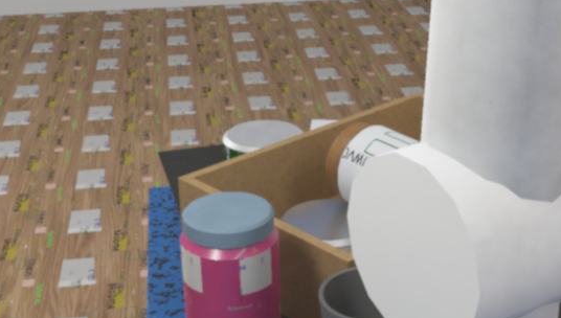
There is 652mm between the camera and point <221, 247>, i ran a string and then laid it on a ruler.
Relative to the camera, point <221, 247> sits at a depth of 652mm.
